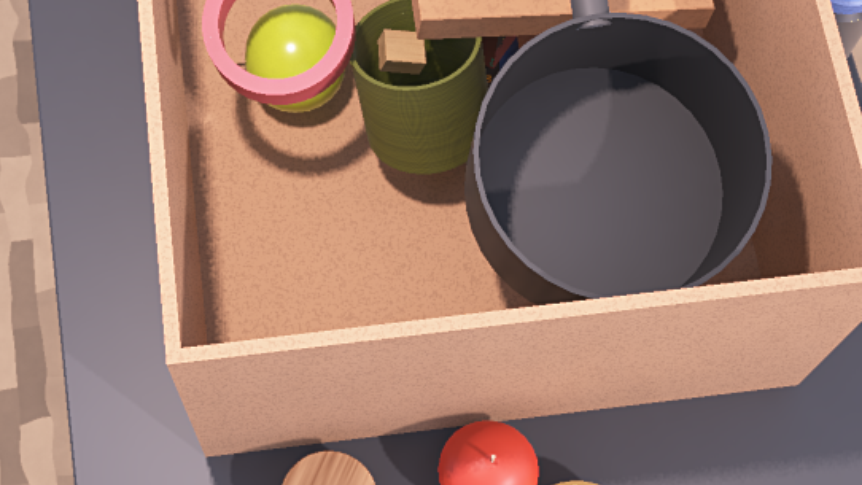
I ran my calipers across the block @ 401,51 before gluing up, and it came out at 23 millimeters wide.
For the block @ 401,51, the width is 23 millimeters.
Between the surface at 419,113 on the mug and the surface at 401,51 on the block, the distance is 42 millimeters.
